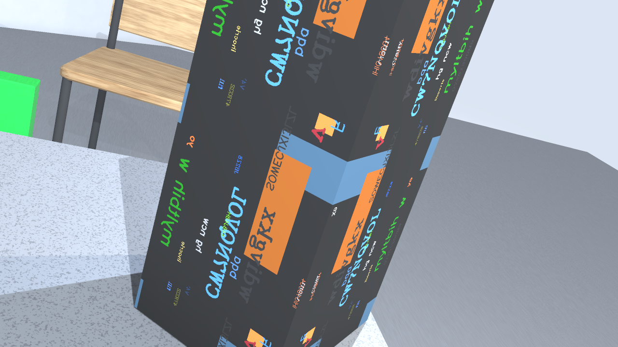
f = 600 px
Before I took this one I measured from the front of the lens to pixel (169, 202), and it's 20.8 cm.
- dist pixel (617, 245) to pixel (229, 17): 301.3 cm.
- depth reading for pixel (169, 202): 20.8 cm.
